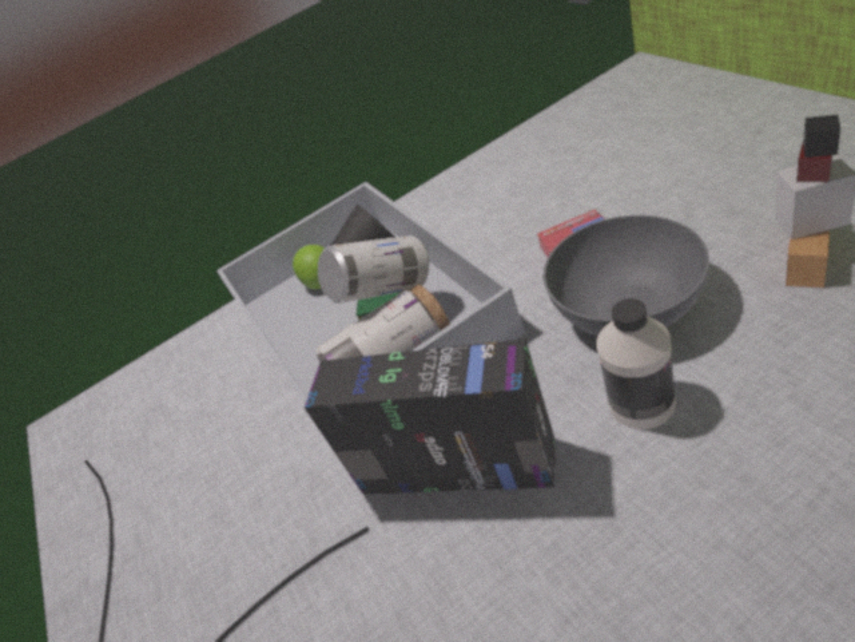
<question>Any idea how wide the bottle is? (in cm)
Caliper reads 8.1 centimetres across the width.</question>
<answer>8.1 centimetres.</answer>
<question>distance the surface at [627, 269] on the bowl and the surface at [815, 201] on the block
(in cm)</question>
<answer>27.1 centimetres.</answer>
